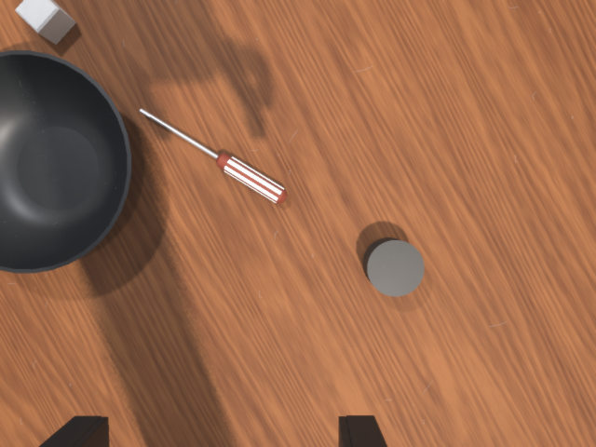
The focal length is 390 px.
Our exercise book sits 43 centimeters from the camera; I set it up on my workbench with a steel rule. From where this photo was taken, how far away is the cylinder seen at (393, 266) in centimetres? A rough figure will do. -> 30
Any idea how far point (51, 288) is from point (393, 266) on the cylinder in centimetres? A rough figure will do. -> 29
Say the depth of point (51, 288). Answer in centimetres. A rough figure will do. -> 34
